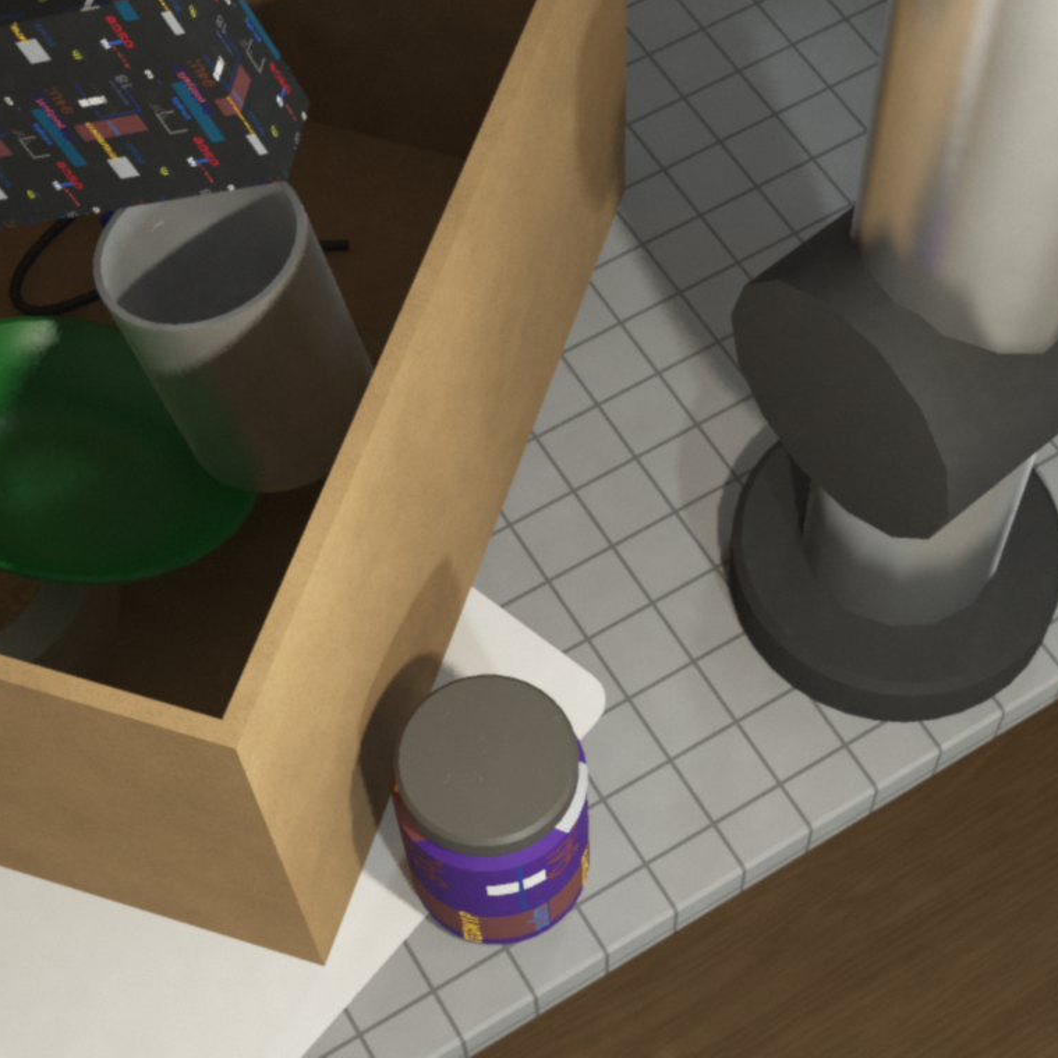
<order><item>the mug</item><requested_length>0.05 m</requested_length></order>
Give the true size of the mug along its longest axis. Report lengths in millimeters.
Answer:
122 mm.
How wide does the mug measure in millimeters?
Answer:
80 mm.
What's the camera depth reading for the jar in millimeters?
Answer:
725 mm.
